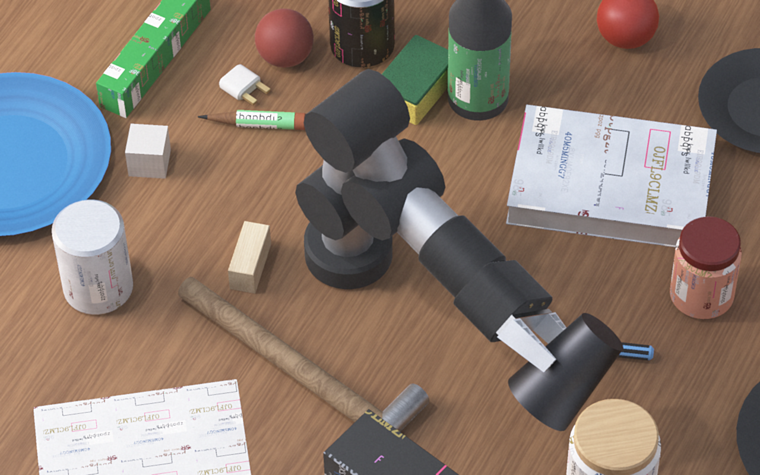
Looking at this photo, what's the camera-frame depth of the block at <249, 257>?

259 centimetres.

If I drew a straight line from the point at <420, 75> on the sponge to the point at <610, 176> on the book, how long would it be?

25 centimetres.

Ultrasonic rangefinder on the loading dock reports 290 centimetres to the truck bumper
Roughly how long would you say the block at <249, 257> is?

7 centimetres.

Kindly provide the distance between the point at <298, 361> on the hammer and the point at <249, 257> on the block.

14 centimetres.

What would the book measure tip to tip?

21 centimetres.

